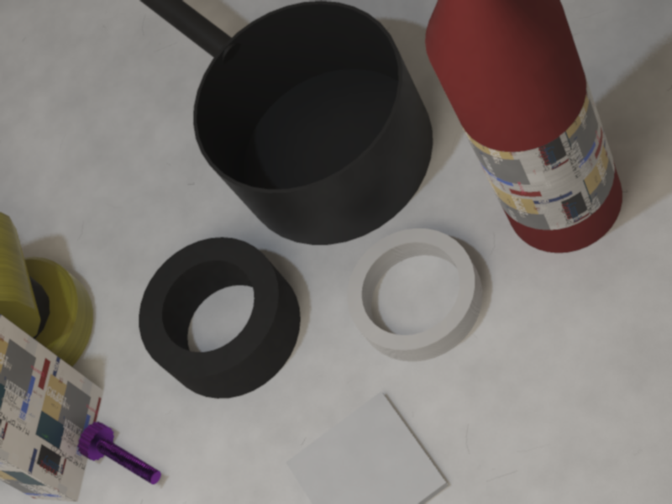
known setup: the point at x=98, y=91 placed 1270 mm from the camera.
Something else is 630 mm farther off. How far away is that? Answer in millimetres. Going by the figure you gave, it's 1900 mm.
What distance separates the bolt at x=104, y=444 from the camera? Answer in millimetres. The range from the camera to the bolt at x=104, y=444 is 1087 mm.
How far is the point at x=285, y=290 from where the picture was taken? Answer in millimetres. In camera coordinates, the point at x=285, y=290 has a depth of 1079 mm.
